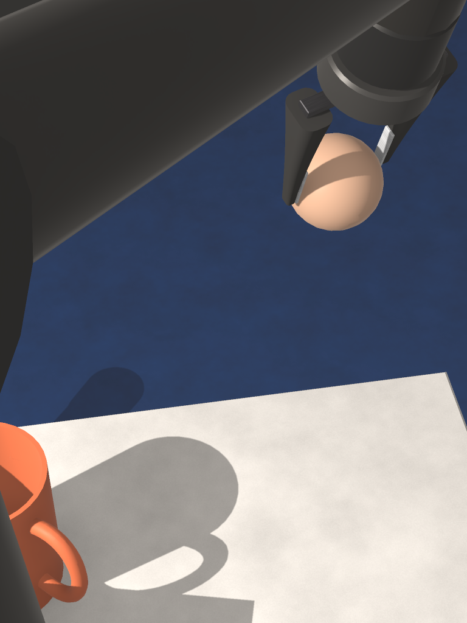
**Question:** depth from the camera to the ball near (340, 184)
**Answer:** 906 millimetres

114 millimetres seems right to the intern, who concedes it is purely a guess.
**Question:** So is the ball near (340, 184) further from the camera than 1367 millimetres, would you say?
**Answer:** No

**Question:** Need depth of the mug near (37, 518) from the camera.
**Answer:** 800 millimetres

